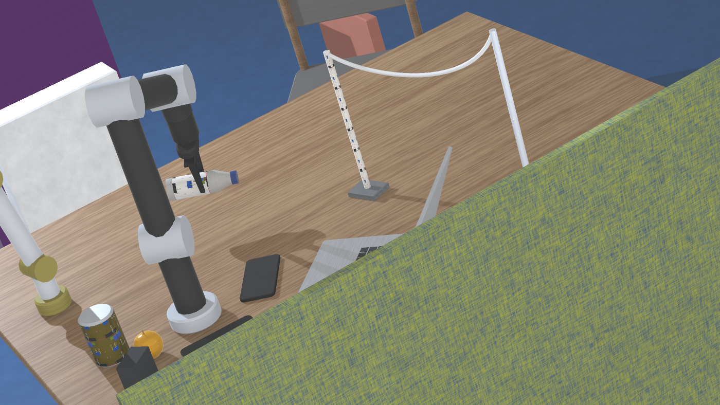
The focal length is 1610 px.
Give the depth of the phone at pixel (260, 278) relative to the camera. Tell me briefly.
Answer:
It's about 3.35 m away.
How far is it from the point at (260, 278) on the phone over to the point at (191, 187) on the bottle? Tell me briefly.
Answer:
roughly 0.31 m
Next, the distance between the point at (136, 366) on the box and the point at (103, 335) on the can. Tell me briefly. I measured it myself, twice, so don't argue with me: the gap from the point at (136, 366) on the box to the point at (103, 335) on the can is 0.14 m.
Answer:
That's given as 0.14 m.
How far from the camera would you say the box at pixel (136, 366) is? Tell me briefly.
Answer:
It's 3.05 m away.
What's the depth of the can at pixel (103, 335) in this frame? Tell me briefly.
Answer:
The depth is 3.16 m.
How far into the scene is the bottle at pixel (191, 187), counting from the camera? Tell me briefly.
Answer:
The camera is 3.51 m from the bottle at pixel (191, 187).
